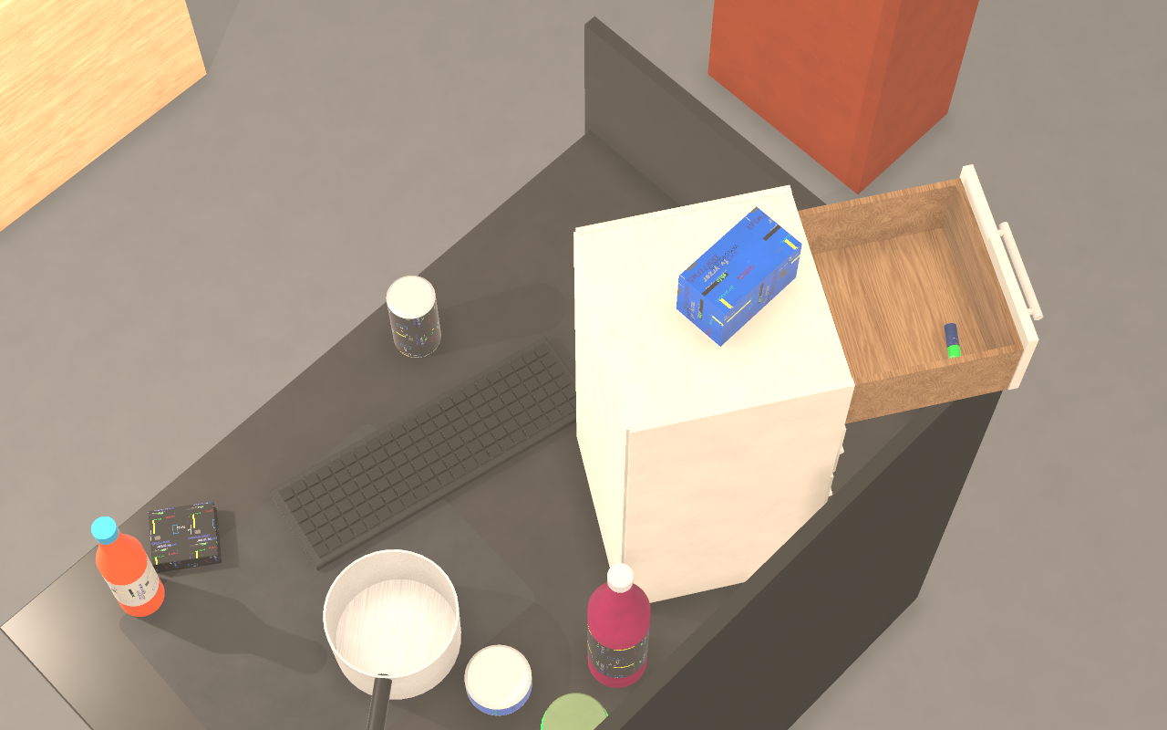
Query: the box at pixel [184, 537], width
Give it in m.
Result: roughly 0.09 metres
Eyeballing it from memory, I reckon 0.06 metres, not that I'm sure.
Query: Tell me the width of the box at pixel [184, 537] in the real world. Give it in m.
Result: roughly 0.09 metres
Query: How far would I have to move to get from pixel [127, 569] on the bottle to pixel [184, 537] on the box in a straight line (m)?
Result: roughly 0.16 metres
